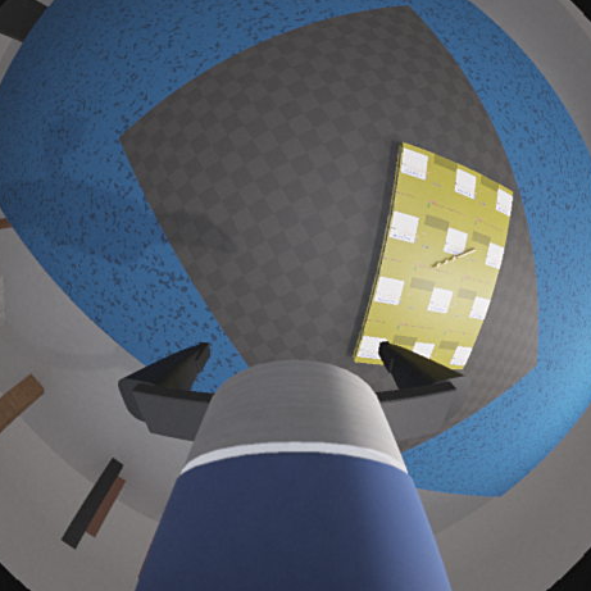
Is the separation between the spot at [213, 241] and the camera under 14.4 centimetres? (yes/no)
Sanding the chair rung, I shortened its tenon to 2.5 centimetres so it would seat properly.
No
